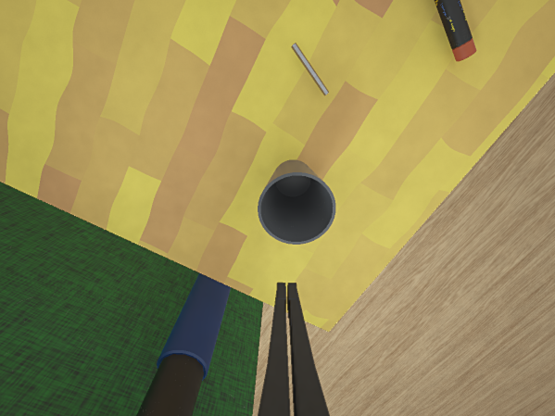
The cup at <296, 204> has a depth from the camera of 33.9 cm.
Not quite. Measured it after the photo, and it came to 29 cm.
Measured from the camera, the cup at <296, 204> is 29 cm away.
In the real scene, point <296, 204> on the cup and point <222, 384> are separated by 43.6 cm, point to point.
